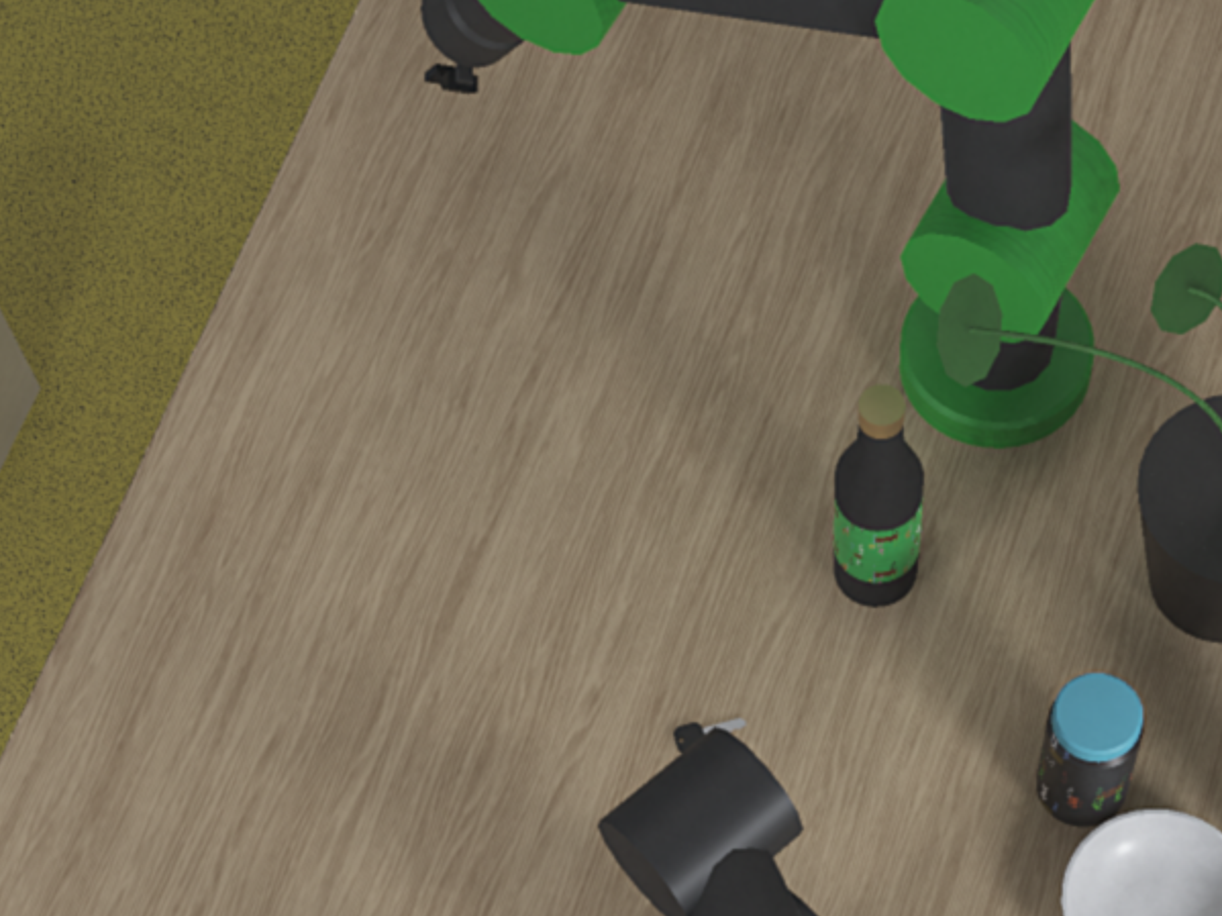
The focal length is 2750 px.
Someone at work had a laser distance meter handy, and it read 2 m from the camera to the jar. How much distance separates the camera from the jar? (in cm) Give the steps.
Depth = 200.0 cm (from the question)
No estimate is needed, so the answer is 200.0 cm.
